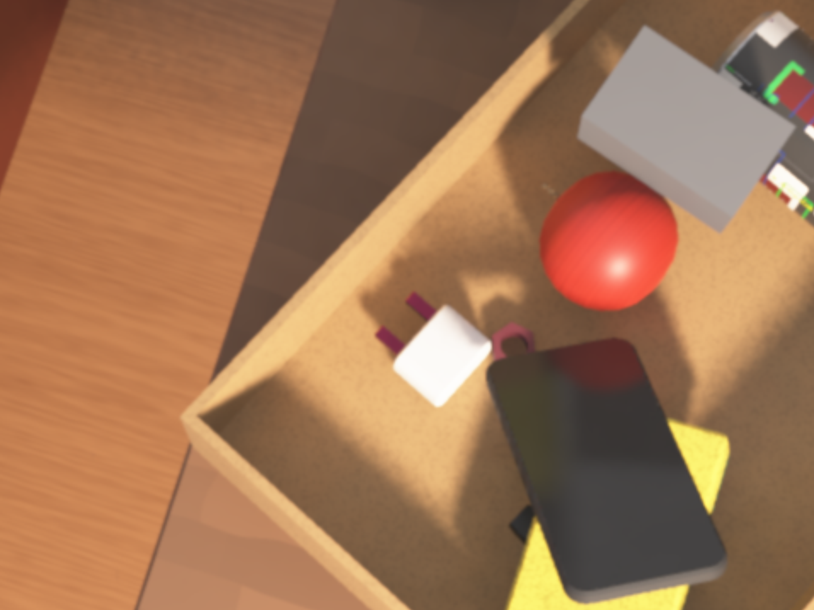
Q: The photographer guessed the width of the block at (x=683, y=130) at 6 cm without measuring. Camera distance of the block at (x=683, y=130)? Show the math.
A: Real size ≈ 7.7 cm
Edge pixels: (608, 79), (756, 179)
Apparent size = √((756 - 608)² + (179 - 79)²) = 179 px
Focal length ≈ 2280 px
Depth = focal length · real size / apparent size = 2280 · 7.7 / 179 = 98.1 cm
